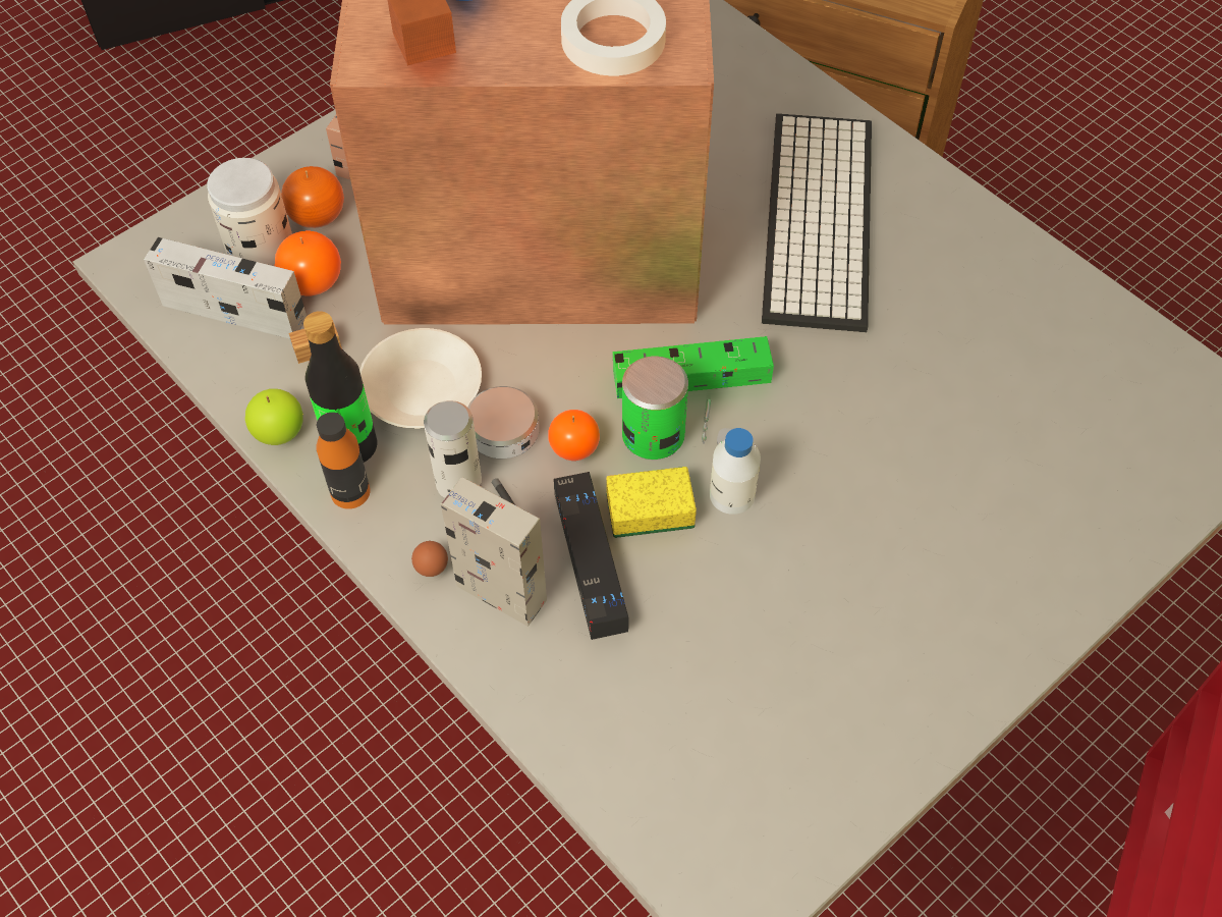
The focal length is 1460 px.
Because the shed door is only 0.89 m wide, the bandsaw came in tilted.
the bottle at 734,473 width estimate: 0.05 m
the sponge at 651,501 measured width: 0.1 m
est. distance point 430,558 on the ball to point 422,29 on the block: 0.55 m
